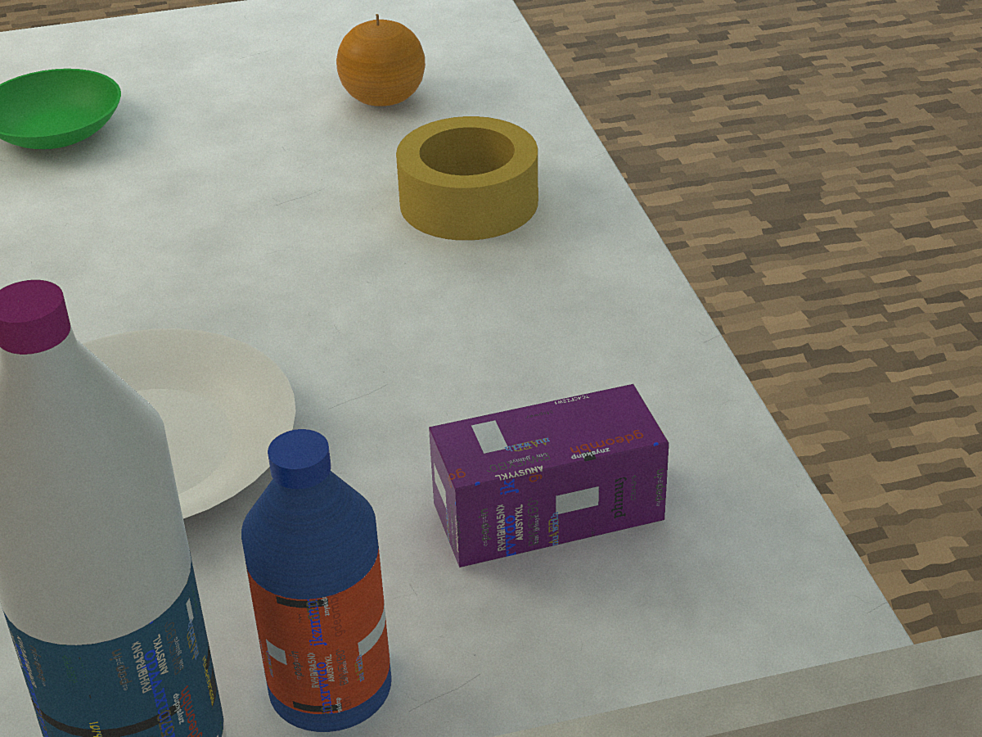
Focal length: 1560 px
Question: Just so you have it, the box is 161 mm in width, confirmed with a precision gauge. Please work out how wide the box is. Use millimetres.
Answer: 161

